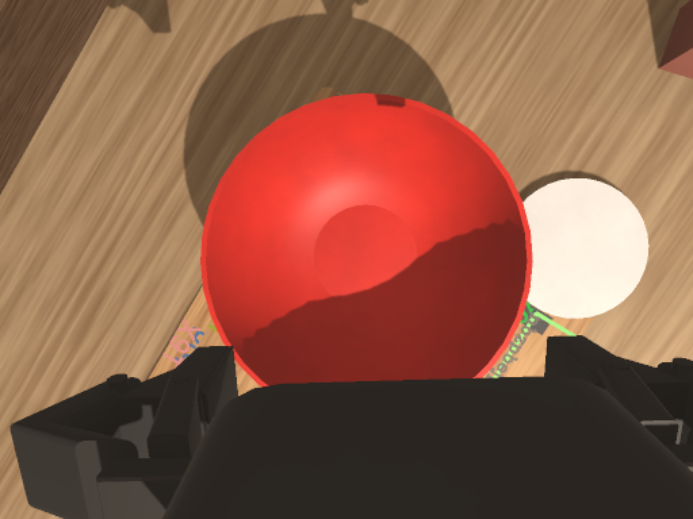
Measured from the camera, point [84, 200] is 32.8 cm away.
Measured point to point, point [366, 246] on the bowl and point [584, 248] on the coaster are 14.6 cm apart.
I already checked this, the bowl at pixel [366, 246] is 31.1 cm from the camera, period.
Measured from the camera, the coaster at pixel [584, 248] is 30.3 cm away.
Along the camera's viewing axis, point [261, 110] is 31.8 cm out.
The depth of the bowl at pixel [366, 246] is 31.1 cm.
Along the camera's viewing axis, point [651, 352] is 30.9 cm out.
